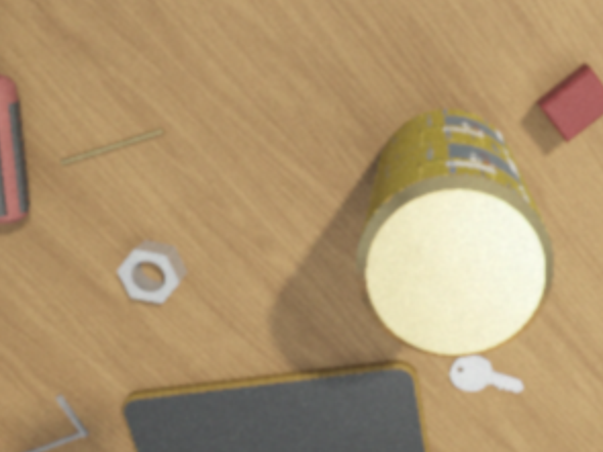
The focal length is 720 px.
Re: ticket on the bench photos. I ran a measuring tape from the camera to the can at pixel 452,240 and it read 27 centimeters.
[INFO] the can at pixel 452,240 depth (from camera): 27 centimeters
